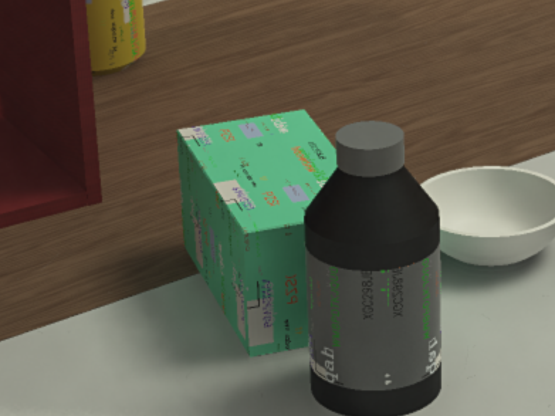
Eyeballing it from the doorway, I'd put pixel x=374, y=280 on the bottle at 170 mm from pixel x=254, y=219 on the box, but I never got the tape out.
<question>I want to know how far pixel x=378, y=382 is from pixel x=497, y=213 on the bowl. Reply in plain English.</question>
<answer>Roughly 200 mm.</answer>
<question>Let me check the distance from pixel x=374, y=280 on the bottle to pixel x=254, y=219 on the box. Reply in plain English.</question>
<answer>About 89 mm, straight-line.</answer>
